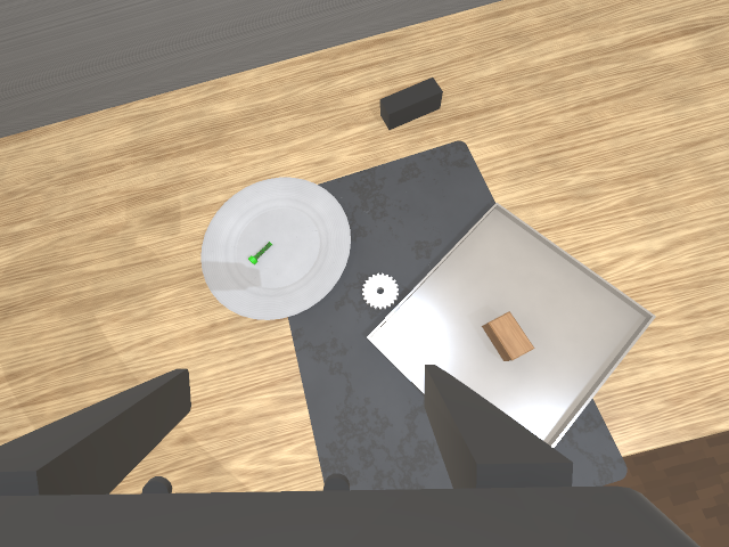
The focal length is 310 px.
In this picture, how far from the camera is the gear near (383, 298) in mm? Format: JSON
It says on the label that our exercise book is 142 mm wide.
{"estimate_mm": 390}

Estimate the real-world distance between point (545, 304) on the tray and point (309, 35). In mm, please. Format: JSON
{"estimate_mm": 608}

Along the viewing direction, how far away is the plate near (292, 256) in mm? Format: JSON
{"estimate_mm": 423}

